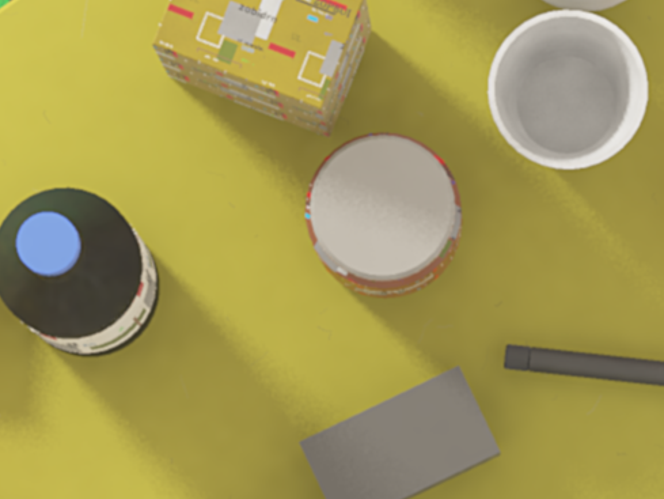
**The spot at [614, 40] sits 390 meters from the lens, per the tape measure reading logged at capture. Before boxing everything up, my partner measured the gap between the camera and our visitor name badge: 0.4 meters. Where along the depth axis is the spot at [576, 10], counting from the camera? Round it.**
Approximately 3.2 meters.

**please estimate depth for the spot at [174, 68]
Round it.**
Approximately 3.1 meters.

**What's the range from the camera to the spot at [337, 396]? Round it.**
Approximately 3.1 meters.

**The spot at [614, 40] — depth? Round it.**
390 meters can't be right. It looks like about 3.1 meters.

